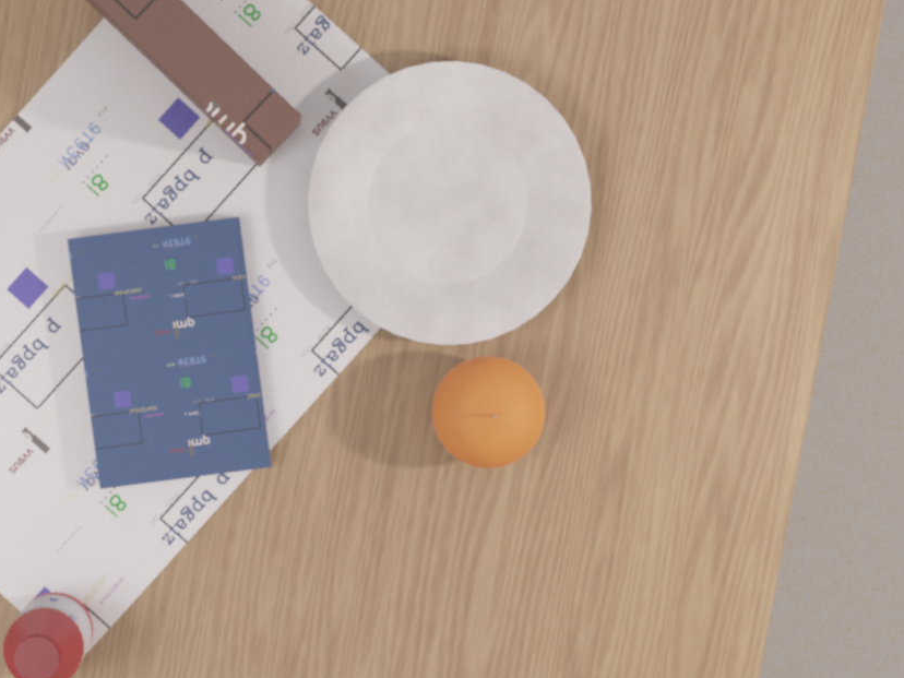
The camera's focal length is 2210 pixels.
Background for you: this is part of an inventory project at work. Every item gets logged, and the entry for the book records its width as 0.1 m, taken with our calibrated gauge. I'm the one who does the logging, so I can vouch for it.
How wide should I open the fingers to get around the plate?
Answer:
0.16 m
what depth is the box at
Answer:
1.2 m
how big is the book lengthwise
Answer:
0.14 m
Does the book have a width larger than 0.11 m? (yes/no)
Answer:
no
